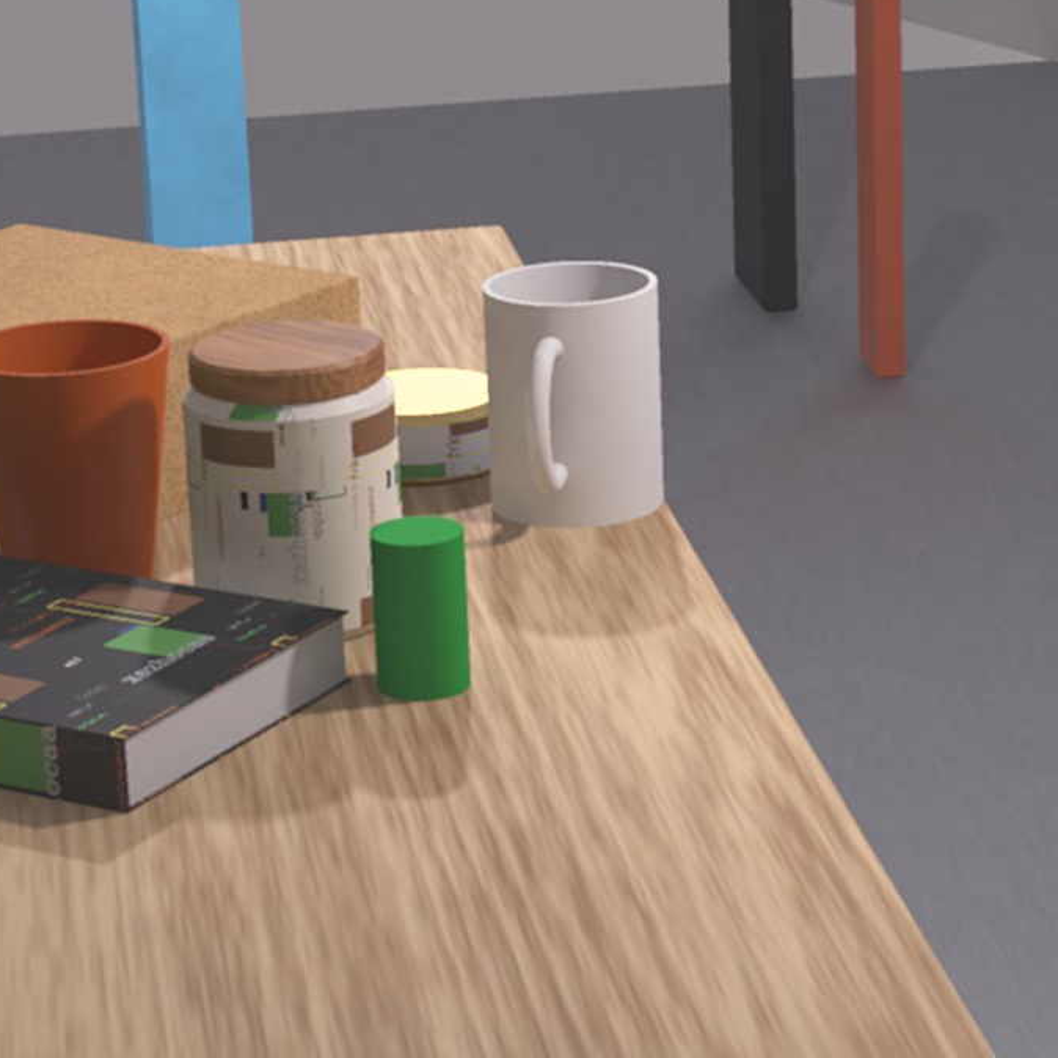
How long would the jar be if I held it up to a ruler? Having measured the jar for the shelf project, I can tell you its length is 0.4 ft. 0.4 ft
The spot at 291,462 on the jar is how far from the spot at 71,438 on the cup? roughly 0.4 ft
